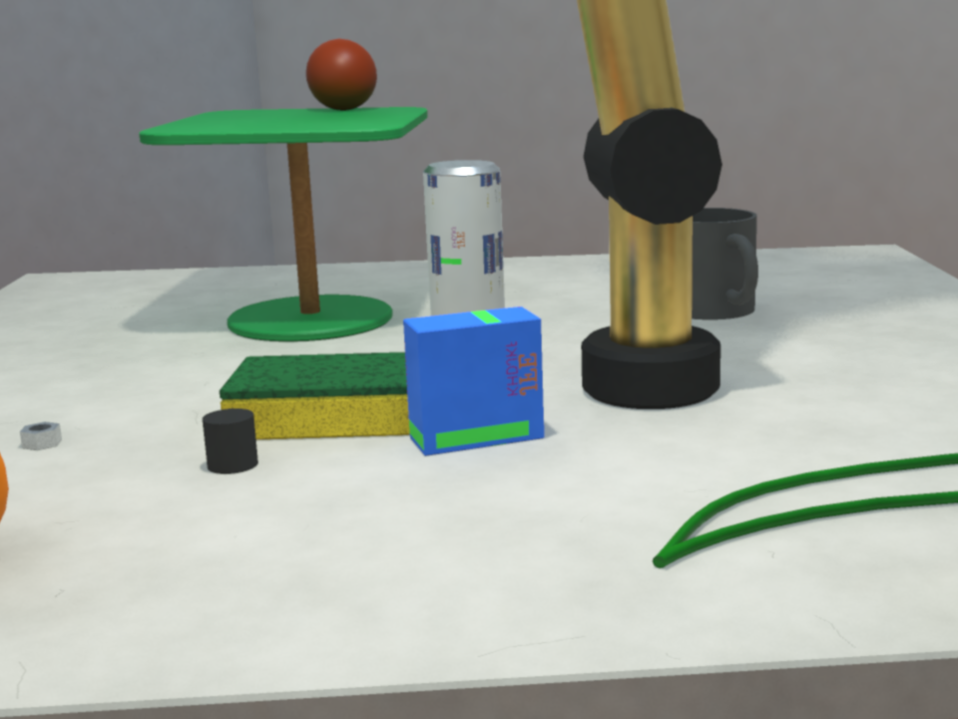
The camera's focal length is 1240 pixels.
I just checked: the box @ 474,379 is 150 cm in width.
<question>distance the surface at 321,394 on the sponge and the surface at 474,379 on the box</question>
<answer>about 9.3 cm</answer>
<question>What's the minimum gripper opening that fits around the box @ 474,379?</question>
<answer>I think there's been a mix-up: it looks like 7.5 cm, not 150 cm.</answer>
